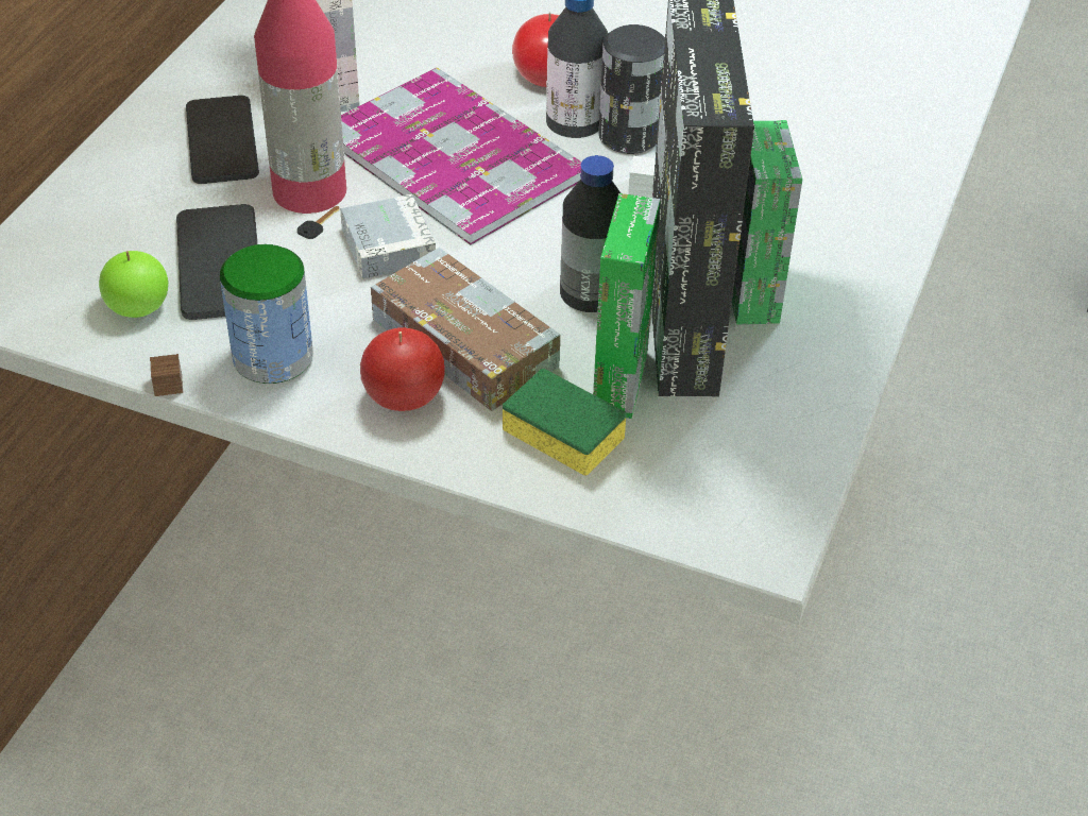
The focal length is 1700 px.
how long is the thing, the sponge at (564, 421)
The span of the sponge at (564, 421) along its longest direction is 10 cm.

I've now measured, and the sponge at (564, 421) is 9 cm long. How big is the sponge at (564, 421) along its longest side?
Along its longest axis, the sponge at (564, 421) measures 9 cm.

